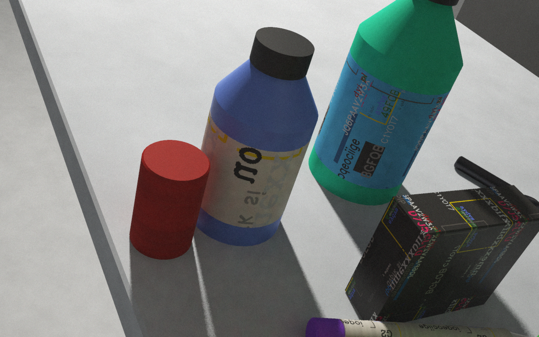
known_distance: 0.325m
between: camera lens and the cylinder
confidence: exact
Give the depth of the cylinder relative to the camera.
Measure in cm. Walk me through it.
Distance = 32.5 cm (given)
Answer: 32.5 cm
